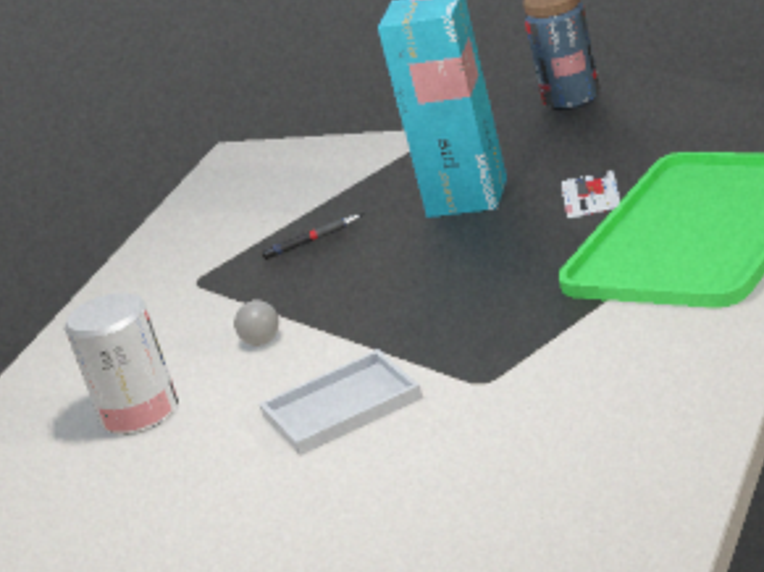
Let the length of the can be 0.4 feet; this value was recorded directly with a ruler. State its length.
0.4 feet.

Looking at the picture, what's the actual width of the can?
0.2 feet.

